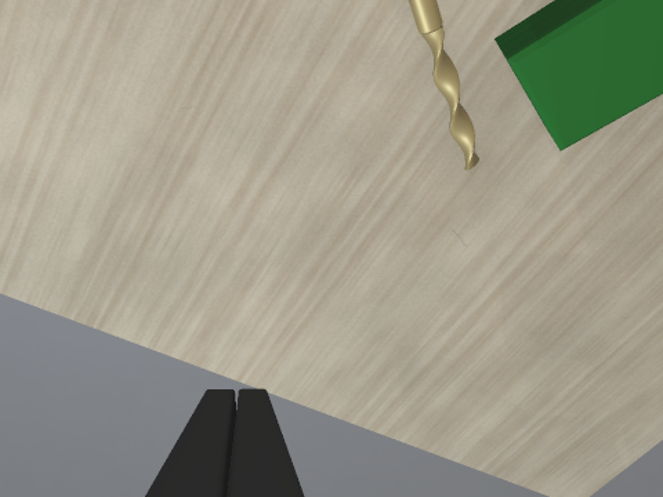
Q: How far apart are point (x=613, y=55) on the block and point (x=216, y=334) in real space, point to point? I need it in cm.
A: 16.1 cm.
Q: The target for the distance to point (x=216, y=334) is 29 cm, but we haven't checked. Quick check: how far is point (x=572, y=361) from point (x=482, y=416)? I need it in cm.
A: 4.3 cm.
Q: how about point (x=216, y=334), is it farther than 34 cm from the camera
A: No.
